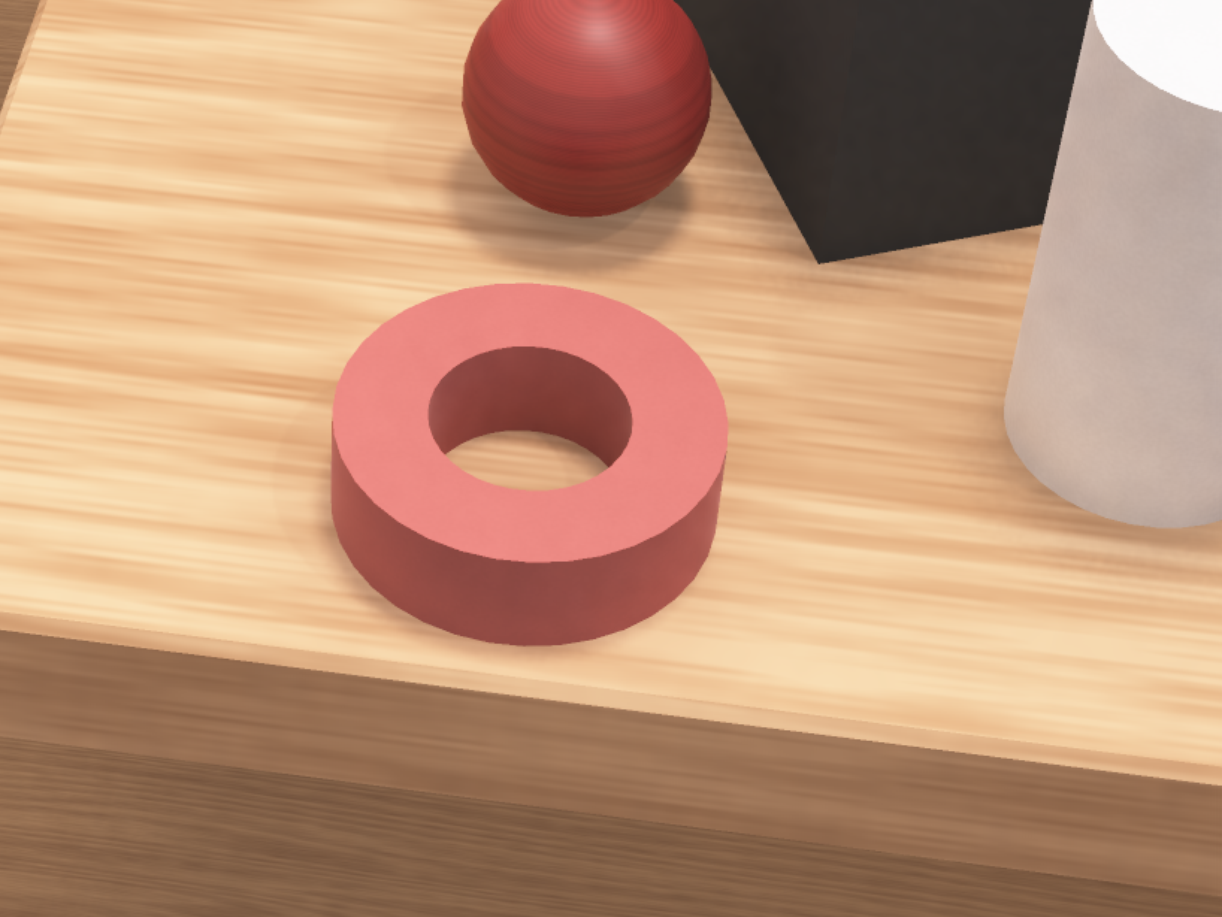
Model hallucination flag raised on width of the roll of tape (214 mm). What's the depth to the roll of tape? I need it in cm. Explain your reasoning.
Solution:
Actual span ≈ 6.0 cm
Endpoints: (332, 461), (724, 469)
Span in the image = √((724 − 332)² + (469 − 461)²) = 392 px
Focal length ≈ 3360 px
Distance from the camera = focal length × actual span / span in the image = 3360 × 6.0 / 392 = 51.4 cm
